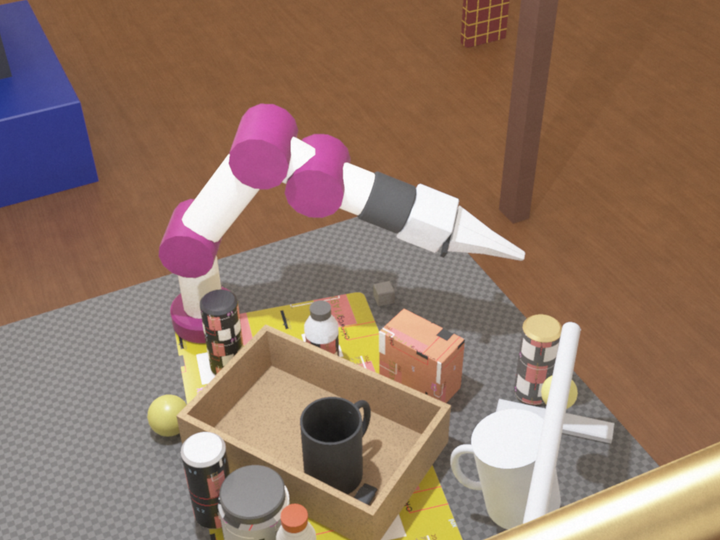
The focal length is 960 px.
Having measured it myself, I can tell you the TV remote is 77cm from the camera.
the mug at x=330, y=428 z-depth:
126.4cm
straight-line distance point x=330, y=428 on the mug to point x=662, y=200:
186.3cm
